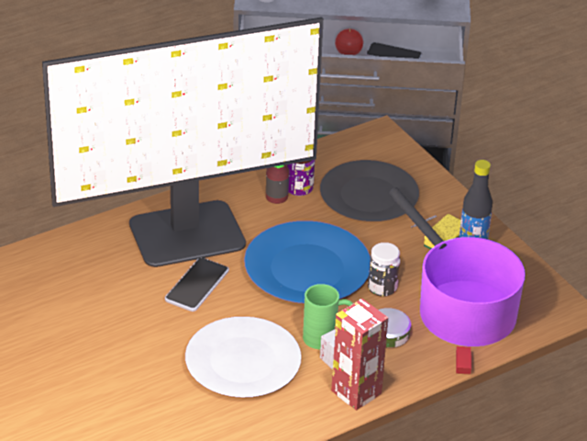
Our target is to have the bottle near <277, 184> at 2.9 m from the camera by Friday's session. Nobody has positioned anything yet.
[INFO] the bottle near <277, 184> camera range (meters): 3.72
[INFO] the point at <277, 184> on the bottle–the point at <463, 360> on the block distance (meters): 0.61
